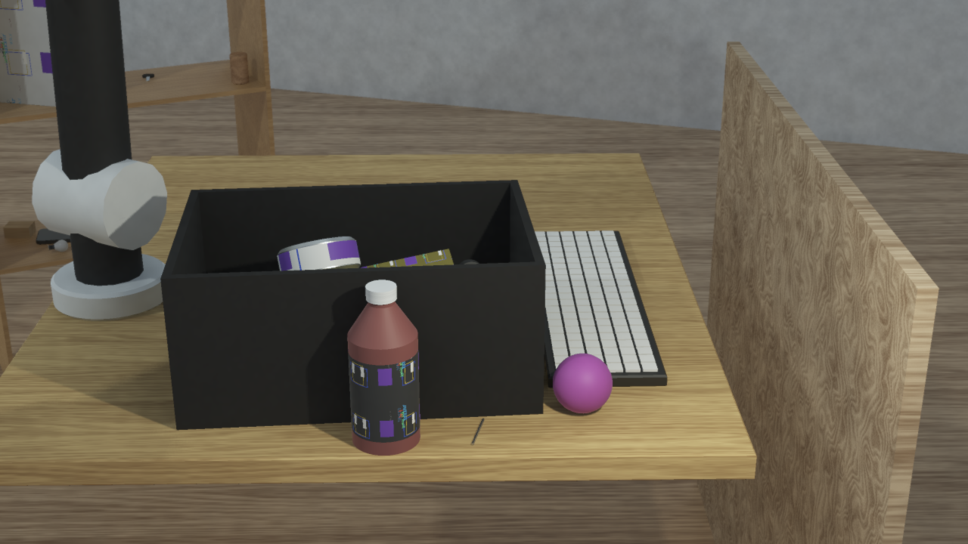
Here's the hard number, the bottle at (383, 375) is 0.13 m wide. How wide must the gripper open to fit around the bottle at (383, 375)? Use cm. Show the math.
True size ~ 13.0 cm, as given
No estimate is needed, so the answer is 13.0 cm.
